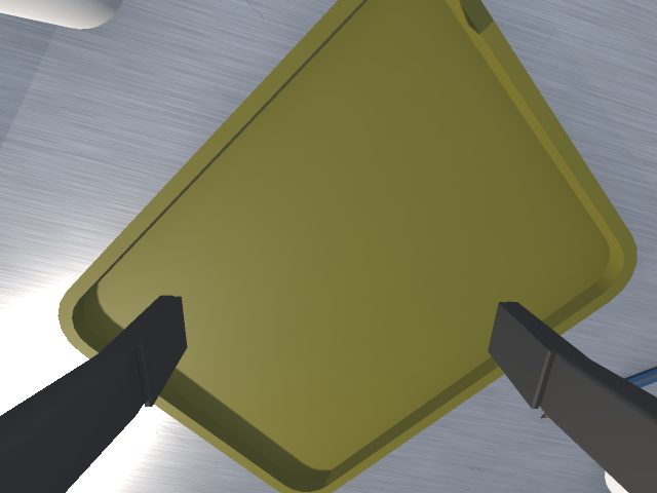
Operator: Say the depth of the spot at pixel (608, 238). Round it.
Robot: 19 cm
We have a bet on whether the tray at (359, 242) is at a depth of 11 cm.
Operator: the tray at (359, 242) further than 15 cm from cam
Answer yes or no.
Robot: yes
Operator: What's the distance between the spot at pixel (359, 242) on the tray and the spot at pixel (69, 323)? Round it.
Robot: 17 cm
